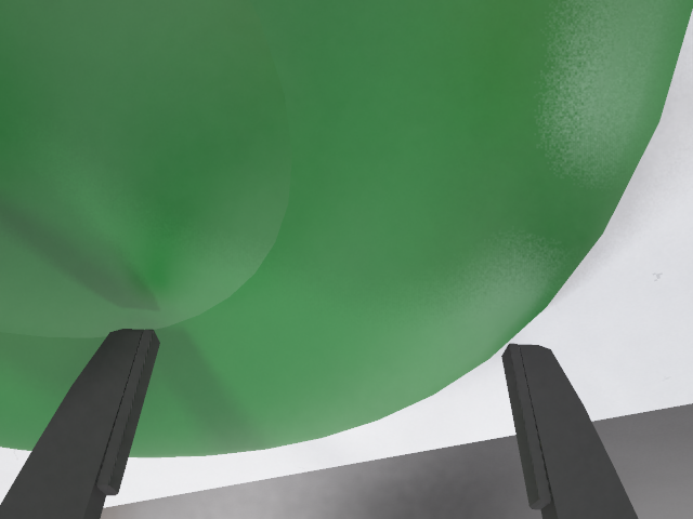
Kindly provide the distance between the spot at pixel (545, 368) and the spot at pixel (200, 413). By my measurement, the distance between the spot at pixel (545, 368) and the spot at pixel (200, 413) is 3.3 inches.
3.3 inches

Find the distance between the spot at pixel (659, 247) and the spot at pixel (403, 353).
2 inches

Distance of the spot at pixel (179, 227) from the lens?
3.6 inches

